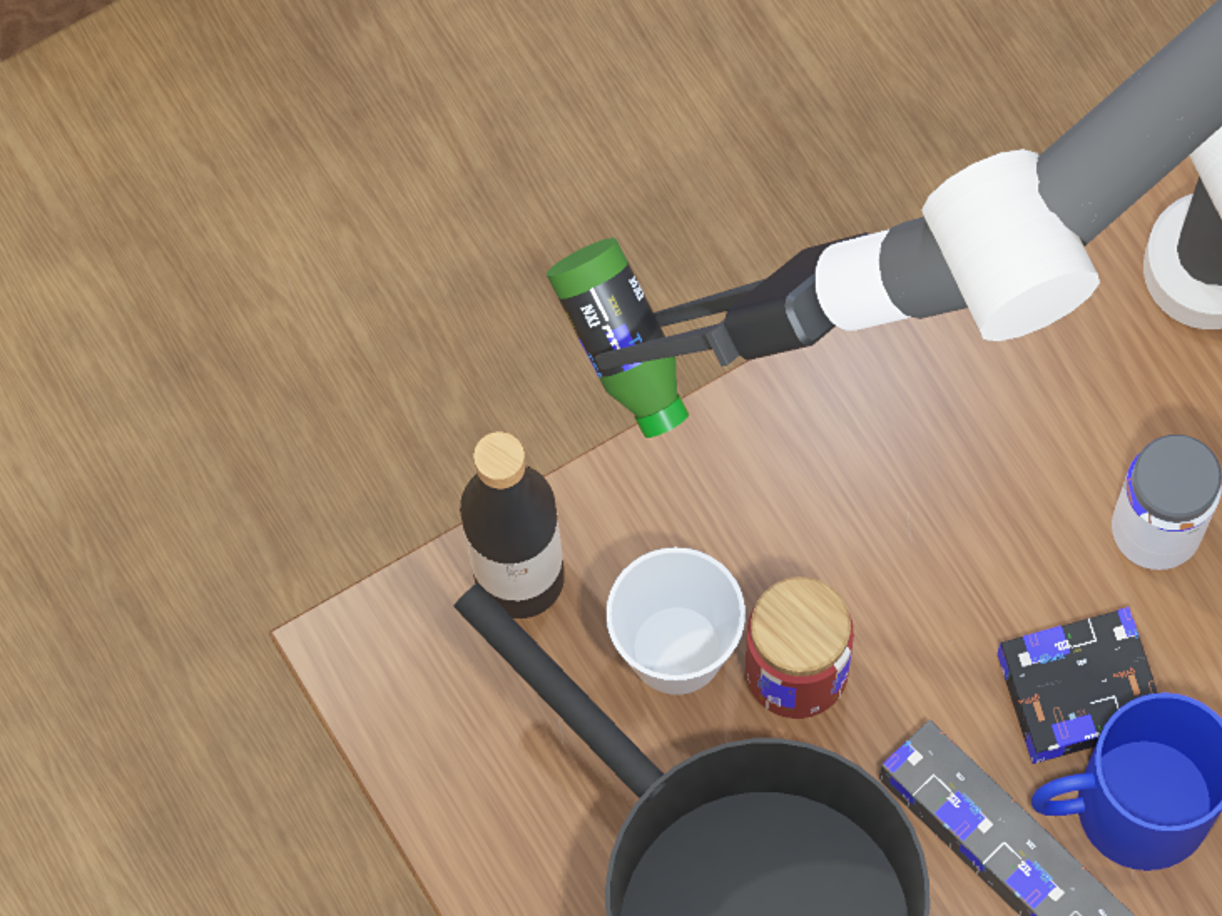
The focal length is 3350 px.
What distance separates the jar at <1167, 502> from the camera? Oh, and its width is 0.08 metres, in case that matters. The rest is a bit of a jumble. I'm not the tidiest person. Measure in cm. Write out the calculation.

Physical span = 8.0 cm (your figure)
Edge pixels: (1124, 483), (1210, 521)
Span in the image = sqrt((1210 - 1124)^2 + (521 - 483)^2) = 94 px
Distance = focal length * physical span / span in the image = 3350 * 8.0 / 94 = 285.1 cm
